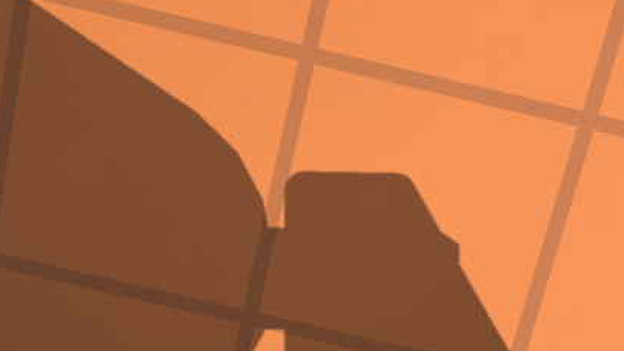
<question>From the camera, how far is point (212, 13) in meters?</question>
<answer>About 0.113 m.</answer>
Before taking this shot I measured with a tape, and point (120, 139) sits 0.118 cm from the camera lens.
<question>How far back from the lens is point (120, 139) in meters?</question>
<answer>0.118 cm can't be right. It looks like about 0.118 m.</answer>
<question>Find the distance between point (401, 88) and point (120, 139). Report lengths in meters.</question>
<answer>About 0.044 m.</answer>
